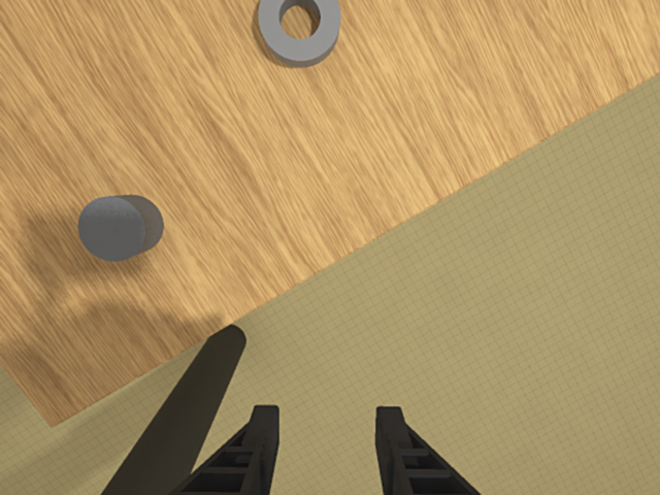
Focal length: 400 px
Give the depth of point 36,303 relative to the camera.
35.5 cm

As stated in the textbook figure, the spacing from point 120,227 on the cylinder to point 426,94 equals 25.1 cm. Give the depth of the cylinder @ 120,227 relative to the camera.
28.6 cm

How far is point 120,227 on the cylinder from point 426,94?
25.1 cm

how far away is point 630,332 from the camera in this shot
95.8 cm

